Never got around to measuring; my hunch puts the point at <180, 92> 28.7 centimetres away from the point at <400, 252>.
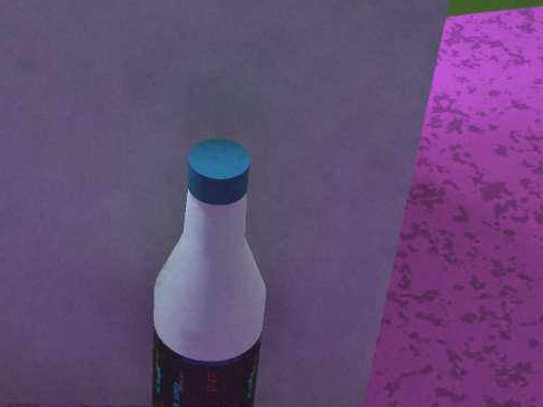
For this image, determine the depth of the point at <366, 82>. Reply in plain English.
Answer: The camera sees the point at <366, 82> at a depth of 63.7 centimetres.
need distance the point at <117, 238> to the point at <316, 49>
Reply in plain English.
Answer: A string stretched from the point at <117, 238> to the point at <316, 49> would measure 16 centimetres.
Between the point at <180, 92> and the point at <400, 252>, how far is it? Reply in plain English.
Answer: From the point at <400, 252> to the point at <180, 92> it is 32.9 centimetres.
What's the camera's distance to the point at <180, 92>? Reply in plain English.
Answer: The depth at the point at <180, 92> is 63.5 centimetres.
